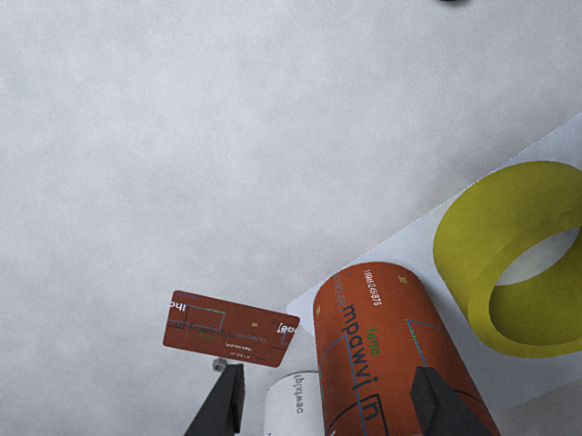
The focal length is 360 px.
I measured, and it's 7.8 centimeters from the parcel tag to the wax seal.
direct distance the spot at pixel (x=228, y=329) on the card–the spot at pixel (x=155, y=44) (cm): 18
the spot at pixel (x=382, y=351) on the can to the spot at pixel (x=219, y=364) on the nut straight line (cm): 14
